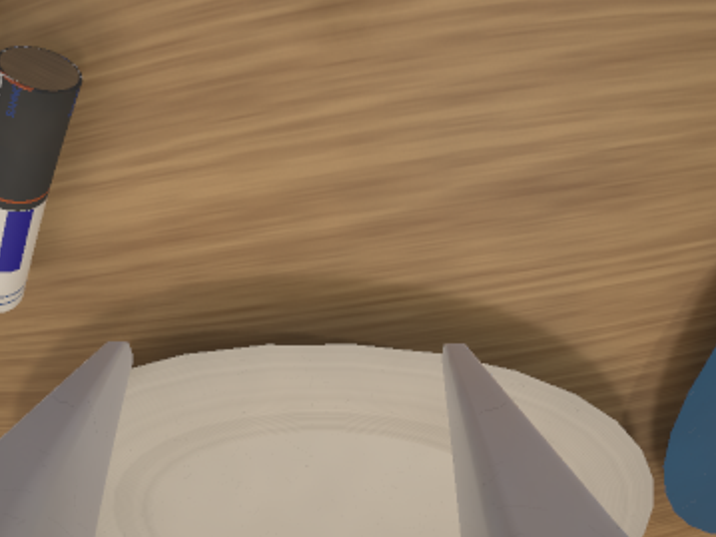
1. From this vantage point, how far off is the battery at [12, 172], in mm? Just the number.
124
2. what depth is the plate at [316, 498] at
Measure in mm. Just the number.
223
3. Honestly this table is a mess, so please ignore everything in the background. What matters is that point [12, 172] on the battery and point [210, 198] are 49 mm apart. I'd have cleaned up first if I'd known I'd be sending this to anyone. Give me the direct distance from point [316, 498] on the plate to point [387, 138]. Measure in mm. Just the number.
143
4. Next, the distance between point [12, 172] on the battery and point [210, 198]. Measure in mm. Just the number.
49
